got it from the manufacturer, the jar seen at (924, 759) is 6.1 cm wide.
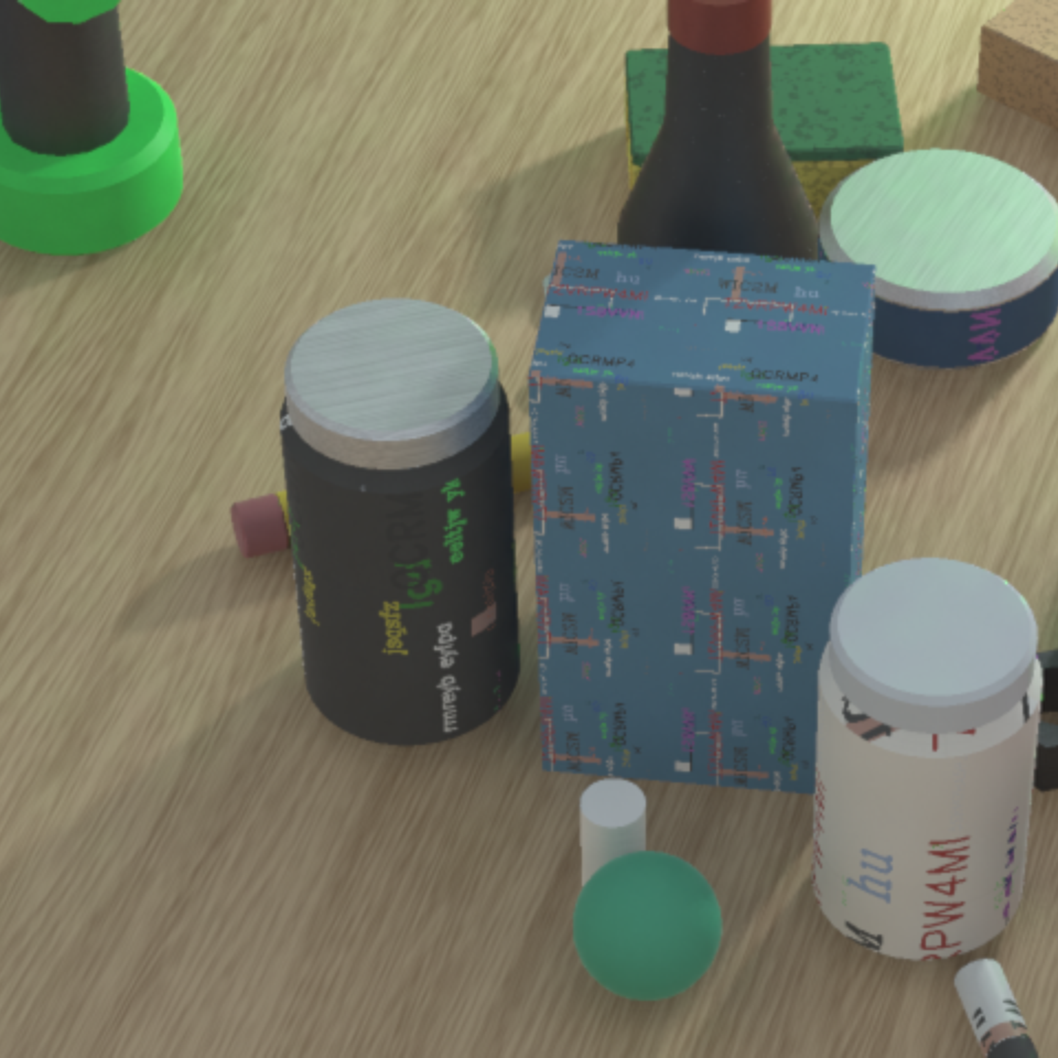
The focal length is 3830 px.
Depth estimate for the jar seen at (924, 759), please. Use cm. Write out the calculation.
True size = 6.1 cm (from the question)
Edge pixels: (816, 754), (1034, 762)
Size in pixels = sqrt((1034 - 816)**2 + (762 - 754)**2) = 218 px
Distance from the camera = focal length * true size / size in pixels = 3830 * 6.1 / 218 = 107.2 cm
